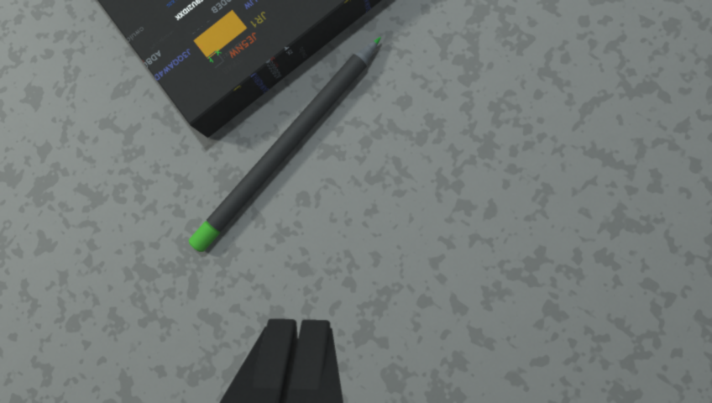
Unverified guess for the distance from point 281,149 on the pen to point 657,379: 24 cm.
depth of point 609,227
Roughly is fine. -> 22 cm
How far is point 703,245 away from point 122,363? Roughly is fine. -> 27 cm
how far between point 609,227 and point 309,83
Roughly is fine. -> 15 cm
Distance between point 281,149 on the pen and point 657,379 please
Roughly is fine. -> 19 cm
